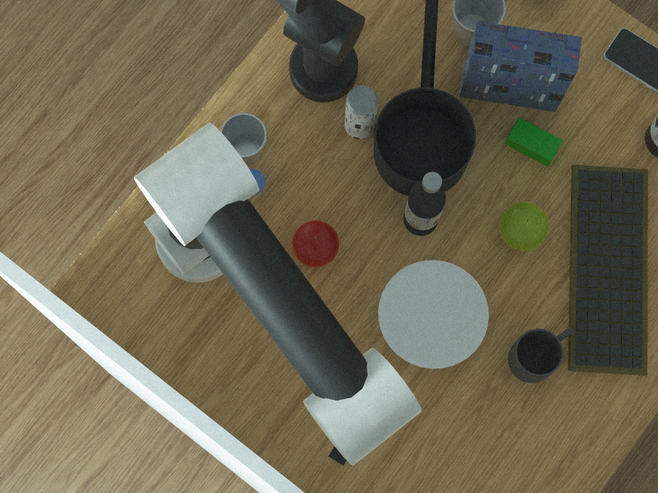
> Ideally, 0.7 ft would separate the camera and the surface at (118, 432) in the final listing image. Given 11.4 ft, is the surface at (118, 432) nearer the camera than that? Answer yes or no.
Yes
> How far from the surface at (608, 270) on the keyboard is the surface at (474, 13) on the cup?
1.7 ft
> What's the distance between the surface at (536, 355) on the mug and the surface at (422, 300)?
0.7 ft
